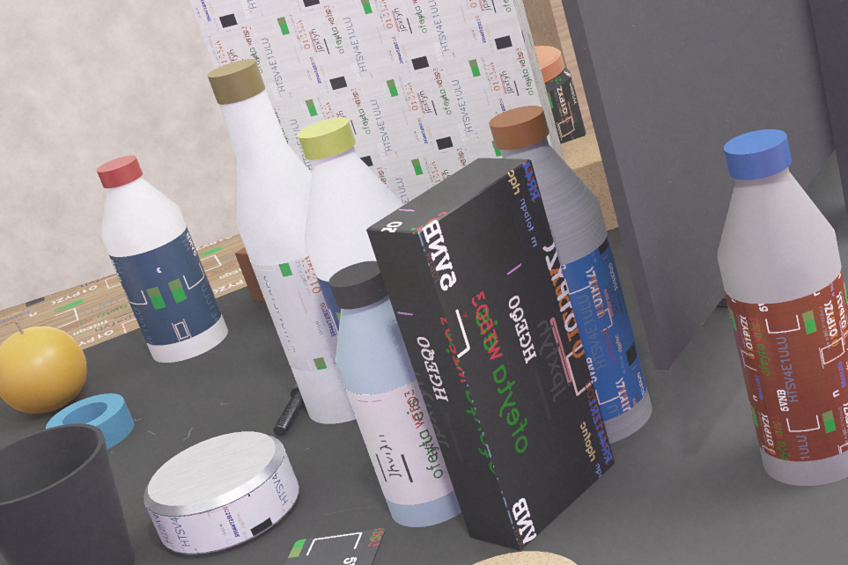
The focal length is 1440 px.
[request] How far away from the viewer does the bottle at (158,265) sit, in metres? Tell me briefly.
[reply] Estimated at 1.055 m.
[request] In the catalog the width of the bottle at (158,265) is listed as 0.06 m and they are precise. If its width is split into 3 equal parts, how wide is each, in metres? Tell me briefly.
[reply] That would be 0.02 m.
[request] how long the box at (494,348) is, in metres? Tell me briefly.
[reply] 0.188 m end to end.
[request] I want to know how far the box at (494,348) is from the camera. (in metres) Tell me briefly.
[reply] 0.715 m.
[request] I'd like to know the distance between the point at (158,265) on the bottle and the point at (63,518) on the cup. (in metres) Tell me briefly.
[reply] 0.318 m
